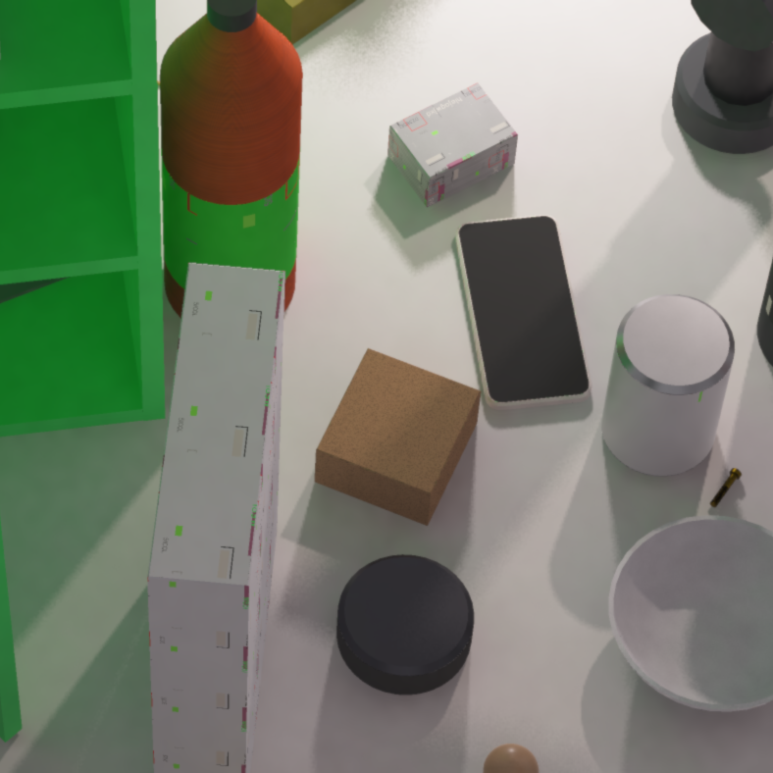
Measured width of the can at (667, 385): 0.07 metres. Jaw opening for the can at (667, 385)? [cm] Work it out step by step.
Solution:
Physical span ≈ 7.0 cm, as given
There's nothing to calculate: the width is 7.0 cm.
